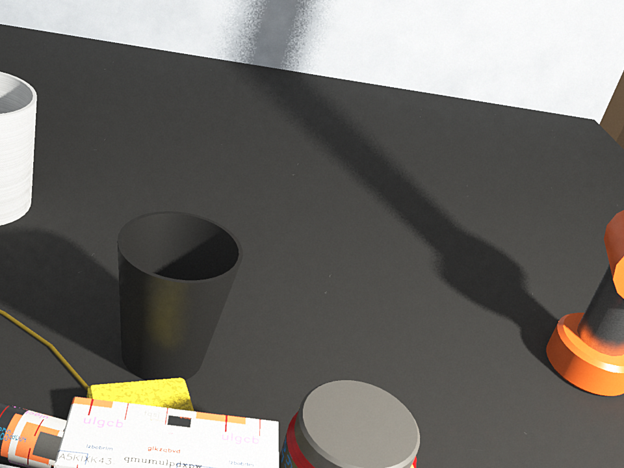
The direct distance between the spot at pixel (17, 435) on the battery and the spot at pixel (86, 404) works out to 17.9 cm.
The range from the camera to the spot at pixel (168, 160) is 88.9 cm.
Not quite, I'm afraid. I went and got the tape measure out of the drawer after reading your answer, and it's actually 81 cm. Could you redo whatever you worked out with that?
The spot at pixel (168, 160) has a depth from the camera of 81 cm.
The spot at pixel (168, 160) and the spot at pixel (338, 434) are 45.9 cm apart.
